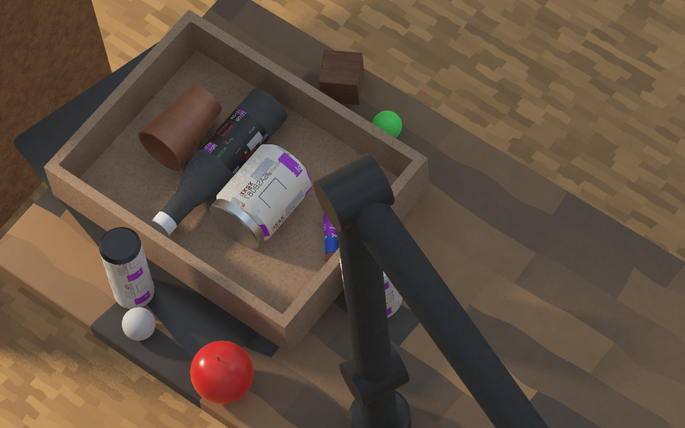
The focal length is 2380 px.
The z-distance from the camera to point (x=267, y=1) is 13.2 feet.
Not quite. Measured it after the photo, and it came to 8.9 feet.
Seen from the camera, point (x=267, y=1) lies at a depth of 8.9 feet.
